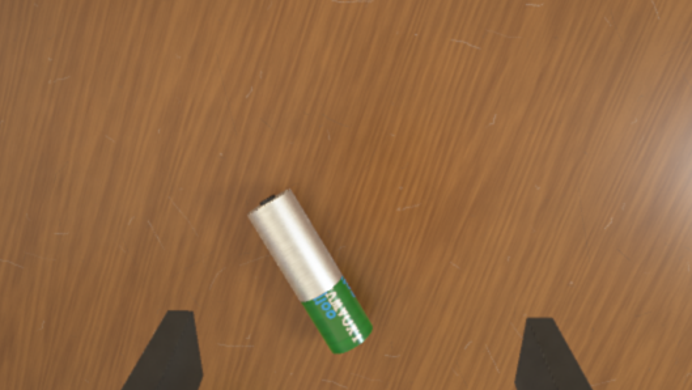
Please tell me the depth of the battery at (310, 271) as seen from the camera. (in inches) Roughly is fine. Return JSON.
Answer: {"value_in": 8}
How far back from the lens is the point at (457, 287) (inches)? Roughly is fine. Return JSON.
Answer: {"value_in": 9}
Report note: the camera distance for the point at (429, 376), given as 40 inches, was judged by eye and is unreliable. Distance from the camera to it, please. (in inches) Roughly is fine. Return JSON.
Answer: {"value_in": 9}
